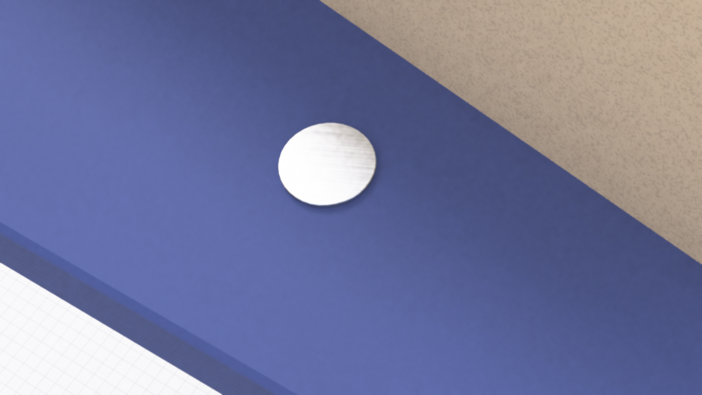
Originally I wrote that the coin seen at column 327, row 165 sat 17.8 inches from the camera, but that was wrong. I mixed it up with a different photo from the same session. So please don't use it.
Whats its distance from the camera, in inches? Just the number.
14.2

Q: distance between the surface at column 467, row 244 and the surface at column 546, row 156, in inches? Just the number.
1.3

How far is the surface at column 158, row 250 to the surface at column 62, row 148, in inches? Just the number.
1.7

